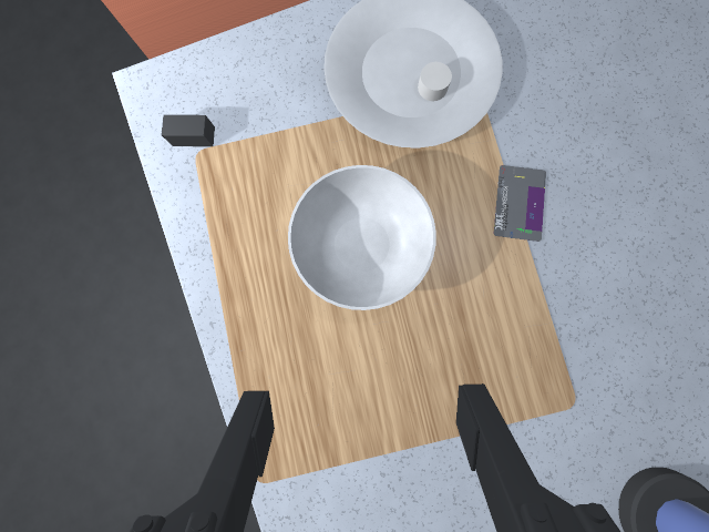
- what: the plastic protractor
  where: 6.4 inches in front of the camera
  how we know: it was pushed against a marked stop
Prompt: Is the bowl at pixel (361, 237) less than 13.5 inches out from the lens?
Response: no

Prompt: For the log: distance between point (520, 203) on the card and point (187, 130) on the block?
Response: Approximately 15.4 inches.

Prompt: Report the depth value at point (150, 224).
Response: Its depth is about 49.1 inches.

